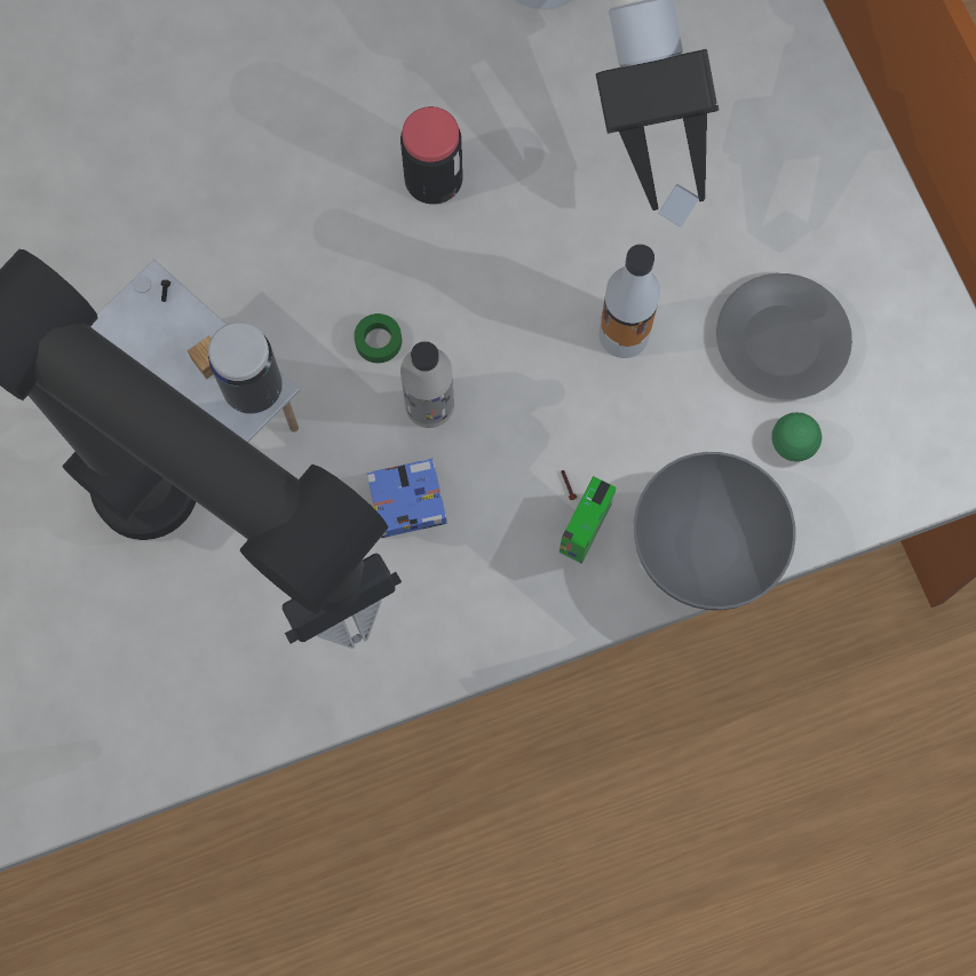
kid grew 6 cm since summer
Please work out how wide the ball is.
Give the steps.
Distance ~ 193.0 cm
Opposite edges: (771, 437), (820, 437)
Span in the image = 820 - 771 = 49 px
Focal length ~ 1700 px
Actual span = distance * span in the image / focal length = 193.0 * 49 / 1700 = 5.6 cm
